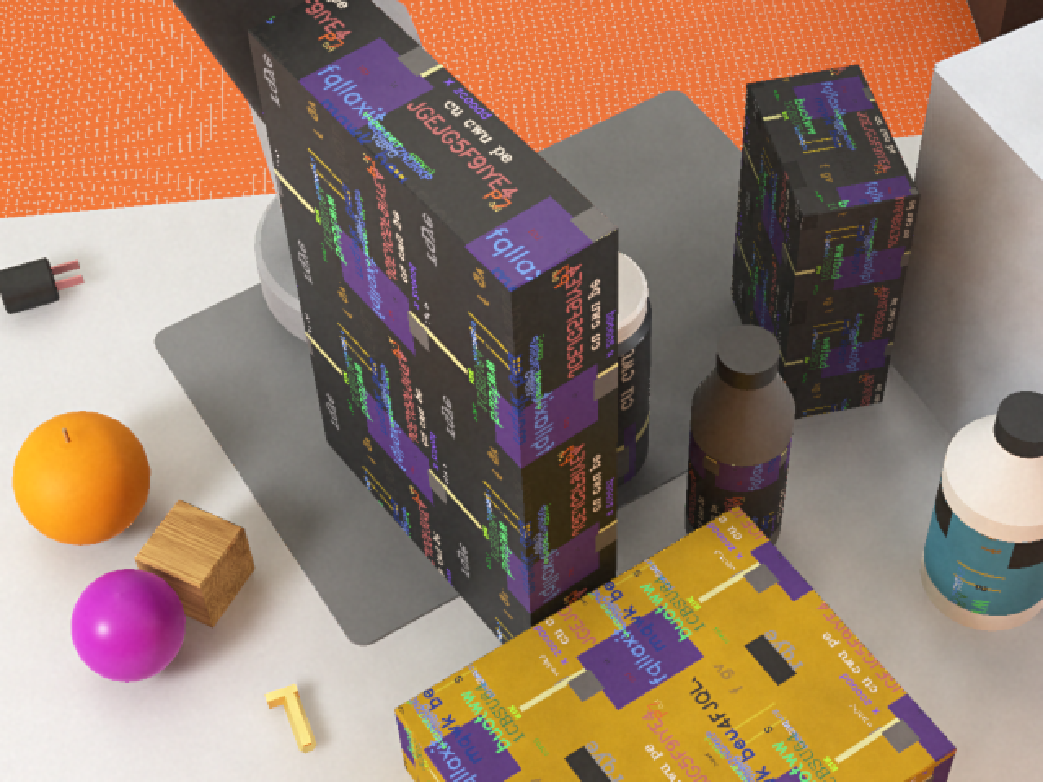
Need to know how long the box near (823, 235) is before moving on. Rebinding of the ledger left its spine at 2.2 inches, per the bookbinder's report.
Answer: 7.6 inches
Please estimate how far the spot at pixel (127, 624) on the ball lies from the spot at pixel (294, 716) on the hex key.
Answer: 3.7 inches
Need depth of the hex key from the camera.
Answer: 38.4 inches
